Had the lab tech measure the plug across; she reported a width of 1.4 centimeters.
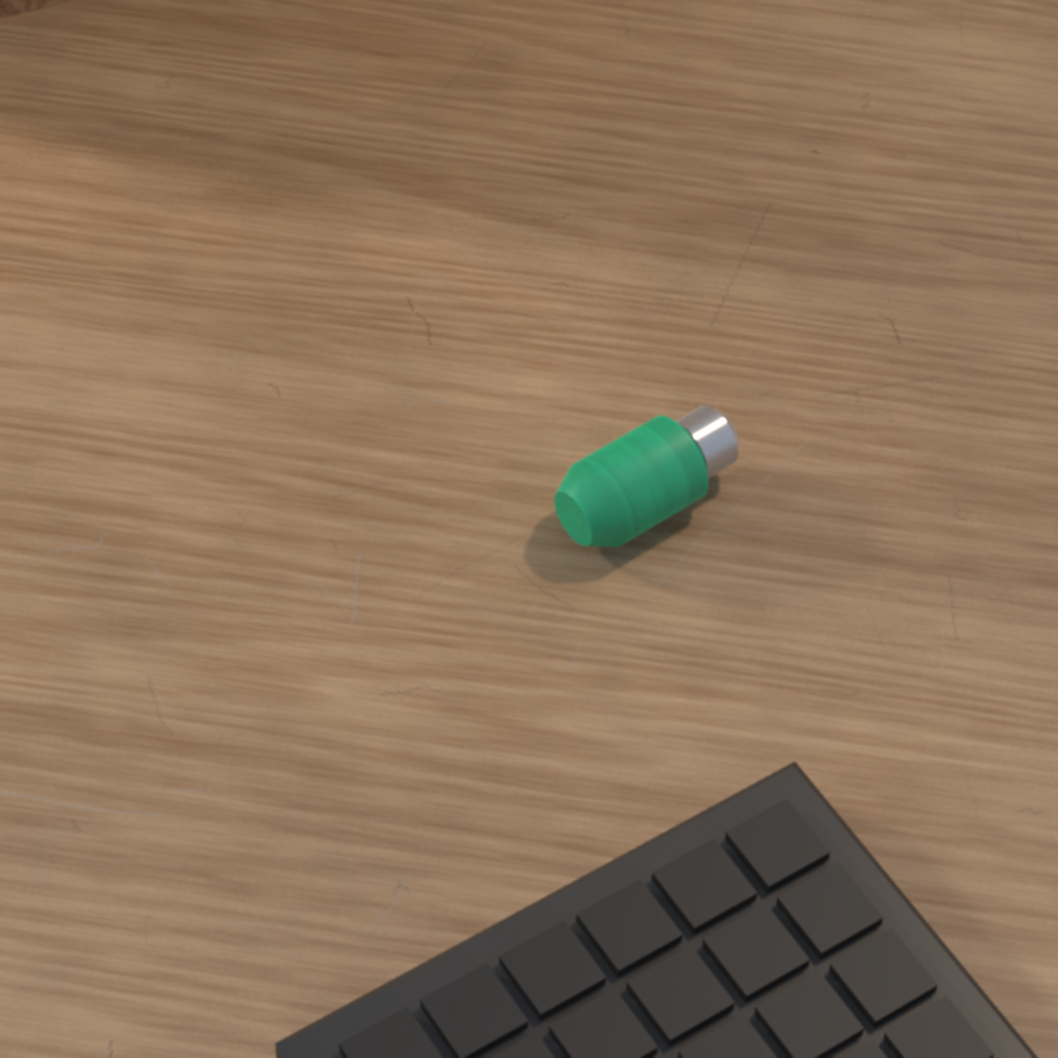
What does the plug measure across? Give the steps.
Physical size ≈ 1.4 cm (as stated)
Answer: 1.4 cm
